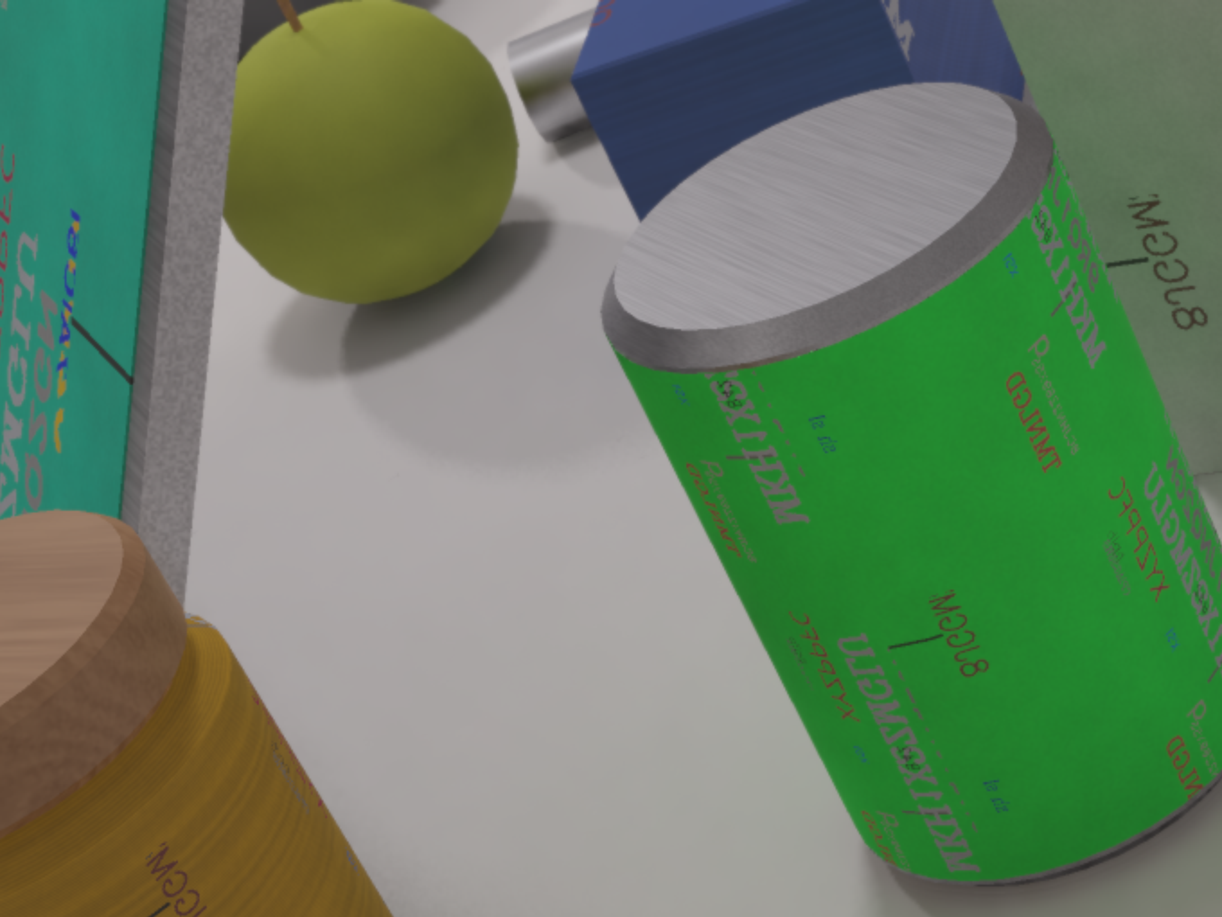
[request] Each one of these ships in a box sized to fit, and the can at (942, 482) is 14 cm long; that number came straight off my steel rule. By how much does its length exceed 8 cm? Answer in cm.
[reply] 6 cm
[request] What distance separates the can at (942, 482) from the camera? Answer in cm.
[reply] 58.5 cm
